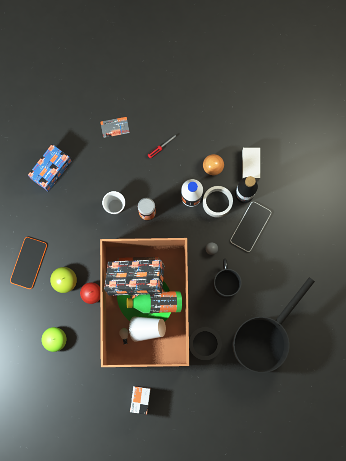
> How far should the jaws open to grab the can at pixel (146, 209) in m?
Approximately 0.05 meters.
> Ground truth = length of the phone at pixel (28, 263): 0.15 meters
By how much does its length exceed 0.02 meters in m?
Going by the figure you gave, it's 0.13 meters.
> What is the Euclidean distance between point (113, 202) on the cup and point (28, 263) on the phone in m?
It comes to 0.32 meters.
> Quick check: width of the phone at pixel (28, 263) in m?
0.07 meters
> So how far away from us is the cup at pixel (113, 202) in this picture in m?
That's 2.99 meters.
